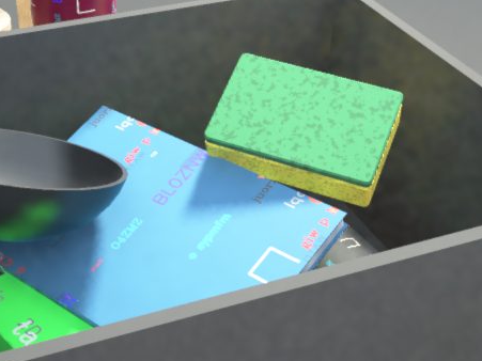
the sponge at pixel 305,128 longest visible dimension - 10.5 centimeters
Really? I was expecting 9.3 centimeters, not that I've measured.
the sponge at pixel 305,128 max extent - 10.5 centimeters
